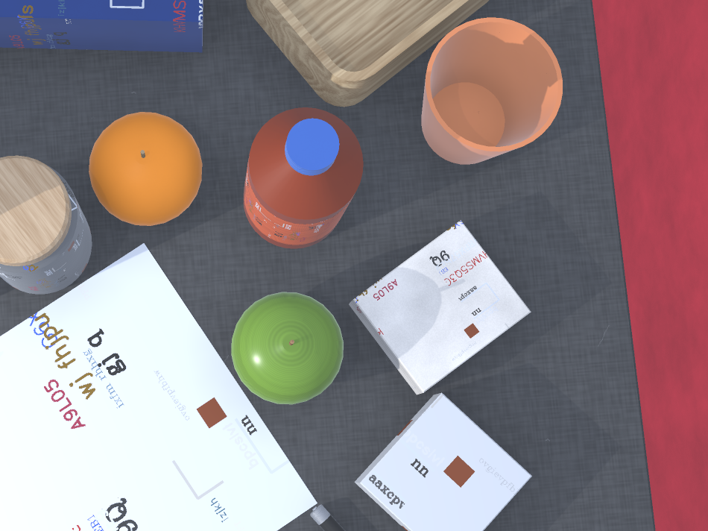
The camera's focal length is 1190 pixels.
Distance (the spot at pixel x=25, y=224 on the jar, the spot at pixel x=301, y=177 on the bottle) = 6.4 in
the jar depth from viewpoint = 27.1 in
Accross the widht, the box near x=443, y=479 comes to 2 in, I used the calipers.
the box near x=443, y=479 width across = 2 in
